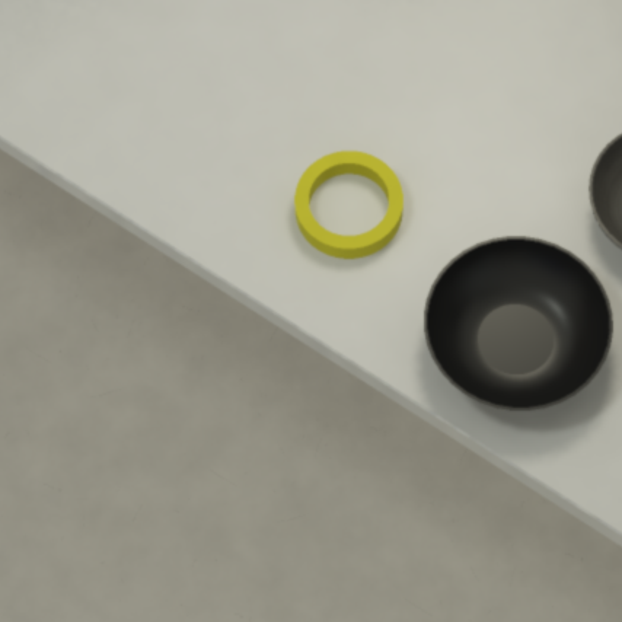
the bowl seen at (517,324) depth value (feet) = 7.3
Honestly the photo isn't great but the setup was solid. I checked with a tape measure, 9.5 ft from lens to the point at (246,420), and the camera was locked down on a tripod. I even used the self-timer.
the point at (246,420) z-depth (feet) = 9.5
